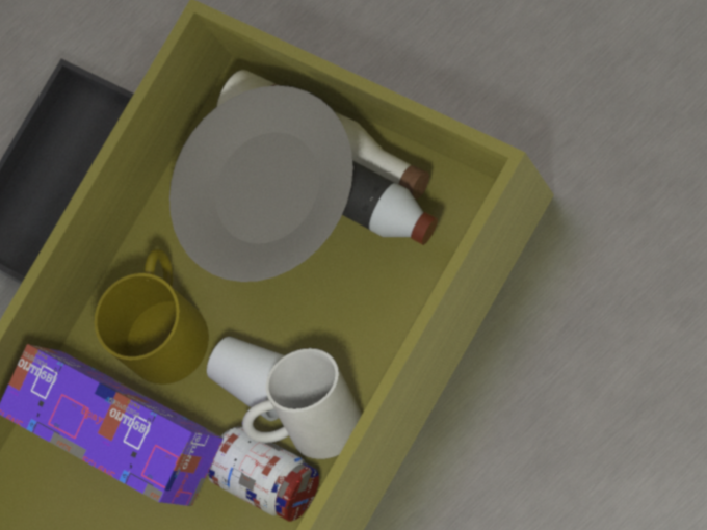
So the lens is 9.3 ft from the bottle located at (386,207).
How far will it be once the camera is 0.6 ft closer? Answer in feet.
8.7 ft
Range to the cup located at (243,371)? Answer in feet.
~9.3 ft
